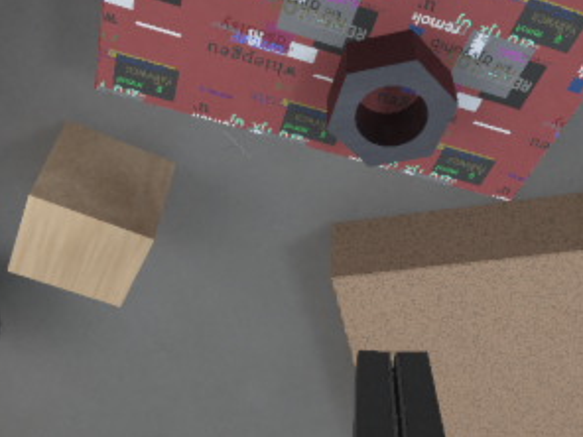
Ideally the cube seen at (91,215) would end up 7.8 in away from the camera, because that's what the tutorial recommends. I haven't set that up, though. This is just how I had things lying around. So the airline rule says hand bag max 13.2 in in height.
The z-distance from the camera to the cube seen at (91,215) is 9 in.
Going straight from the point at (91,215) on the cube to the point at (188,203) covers 2.3 in.
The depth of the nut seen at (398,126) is 7.7 in.
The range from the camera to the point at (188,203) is 11 in.
